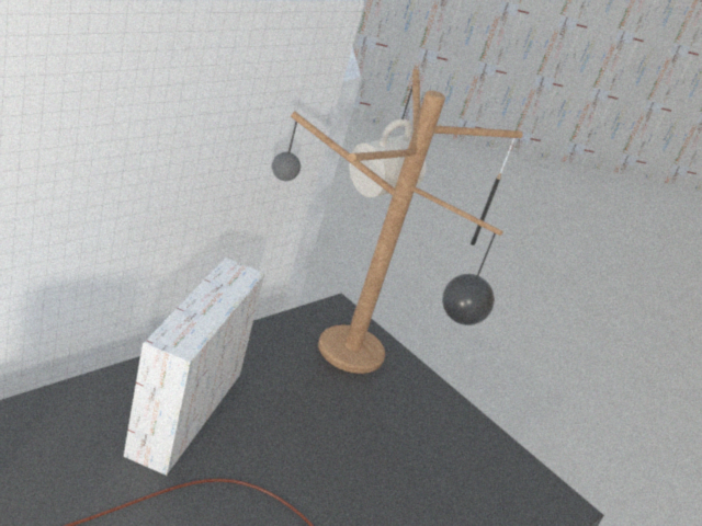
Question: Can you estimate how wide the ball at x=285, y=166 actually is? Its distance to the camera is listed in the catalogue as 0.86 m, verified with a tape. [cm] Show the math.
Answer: Depth ≈ 86.0 cm (your figure)
Edges: (272, 166), (299, 166)
Size in the image = 299 − 272 = 27 px
Focal length ≈ 870 px
Physical size = depth × size in the image / focal length = 86.0 × 27 / 870 = 2.7 cm
